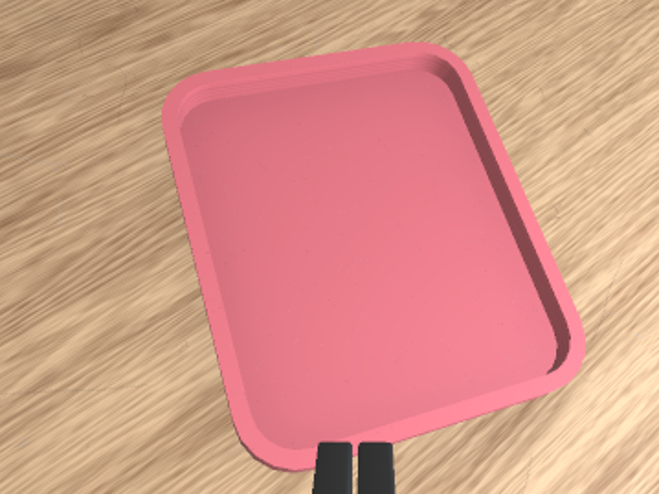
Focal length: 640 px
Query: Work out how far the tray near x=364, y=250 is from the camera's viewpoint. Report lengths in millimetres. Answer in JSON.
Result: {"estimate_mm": 283}
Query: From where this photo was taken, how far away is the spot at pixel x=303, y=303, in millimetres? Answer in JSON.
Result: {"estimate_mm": 270}
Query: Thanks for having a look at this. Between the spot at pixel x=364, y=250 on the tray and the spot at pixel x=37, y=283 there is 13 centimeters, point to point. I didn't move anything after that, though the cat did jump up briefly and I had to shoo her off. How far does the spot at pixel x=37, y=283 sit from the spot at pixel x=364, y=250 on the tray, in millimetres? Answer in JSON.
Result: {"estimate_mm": 130}
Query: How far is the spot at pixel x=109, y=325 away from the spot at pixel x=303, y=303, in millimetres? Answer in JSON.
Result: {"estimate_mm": 75}
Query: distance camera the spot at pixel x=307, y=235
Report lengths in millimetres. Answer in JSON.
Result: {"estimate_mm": 273}
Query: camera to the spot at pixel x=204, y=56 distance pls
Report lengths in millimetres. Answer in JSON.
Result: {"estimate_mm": 306}
